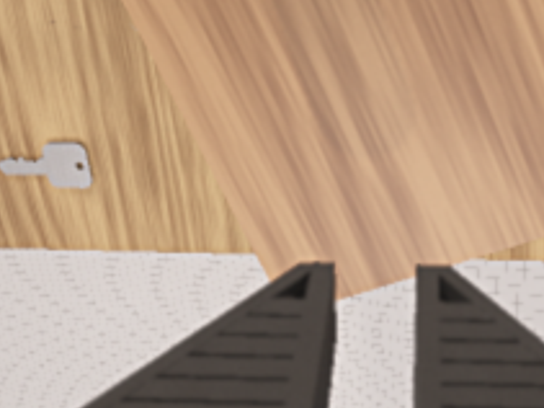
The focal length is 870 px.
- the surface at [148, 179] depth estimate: 0.418 meters.
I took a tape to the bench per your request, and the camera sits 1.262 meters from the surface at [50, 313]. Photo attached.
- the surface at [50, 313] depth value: 1.262 meters.
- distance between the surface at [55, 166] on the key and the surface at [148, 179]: 0.043 meters.
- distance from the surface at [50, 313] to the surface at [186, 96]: 0.941 meters.
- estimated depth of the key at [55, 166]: 0.413 meters.
